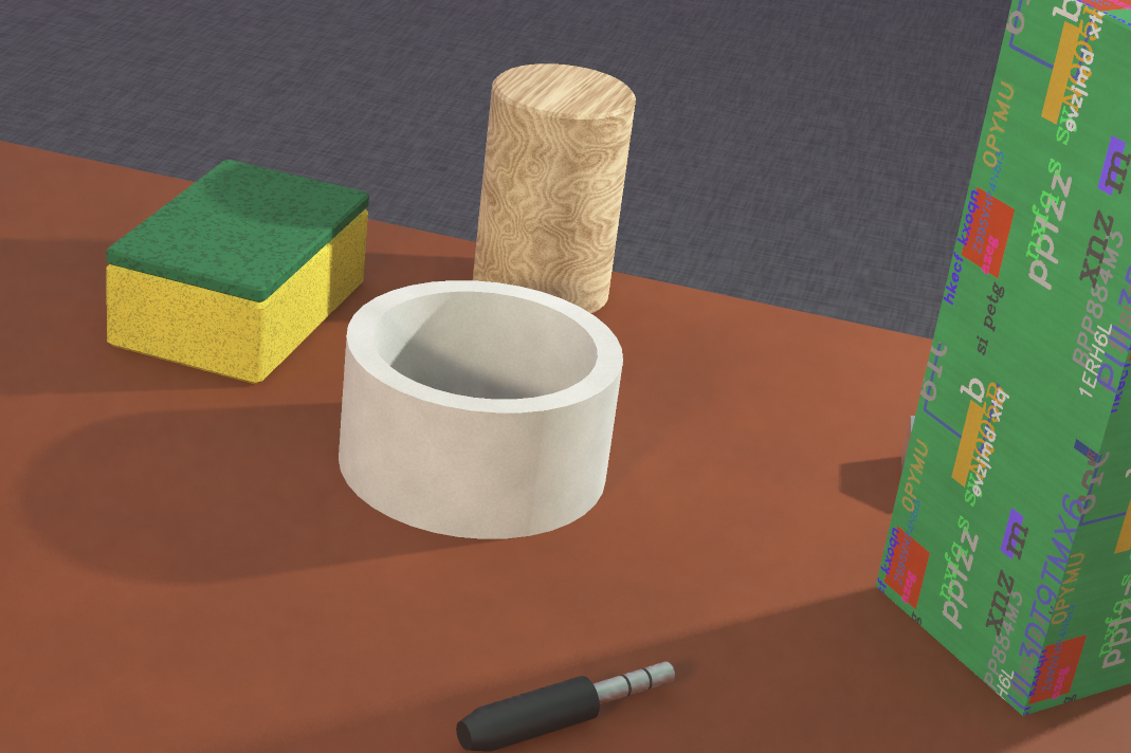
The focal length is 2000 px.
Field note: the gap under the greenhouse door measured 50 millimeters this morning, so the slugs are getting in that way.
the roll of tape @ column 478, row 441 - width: 90 millimeters
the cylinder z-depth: 764 millimeters
